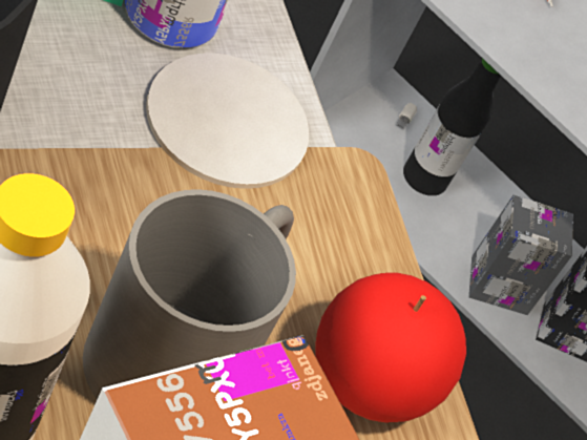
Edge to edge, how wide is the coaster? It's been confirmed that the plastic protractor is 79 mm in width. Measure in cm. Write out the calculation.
Distance from the camera ≈ 95.0 cm
Edge pixels: (152, 83), (301, 157)
Size in the image = √((301 − 152)² + (157 − 83)²) = 166 px
Focal length ≈ 1780 px
Actual size = distance from the camera × size in the image / focal length = 95.0 × 166 / 1780 = 8.9 cm
